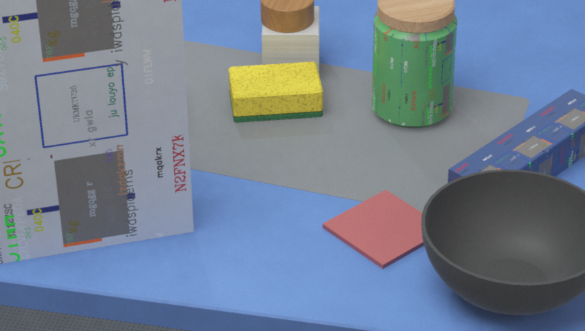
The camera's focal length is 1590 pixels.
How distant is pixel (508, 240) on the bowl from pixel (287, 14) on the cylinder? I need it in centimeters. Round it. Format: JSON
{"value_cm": 34}
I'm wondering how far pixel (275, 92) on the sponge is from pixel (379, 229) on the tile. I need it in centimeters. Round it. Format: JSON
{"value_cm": 20}
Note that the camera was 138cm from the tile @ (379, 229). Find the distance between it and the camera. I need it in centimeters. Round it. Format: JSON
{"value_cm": 138}
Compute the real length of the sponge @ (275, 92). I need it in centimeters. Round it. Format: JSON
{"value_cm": 9}
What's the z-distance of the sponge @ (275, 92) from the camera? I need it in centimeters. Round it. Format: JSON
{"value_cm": 151}
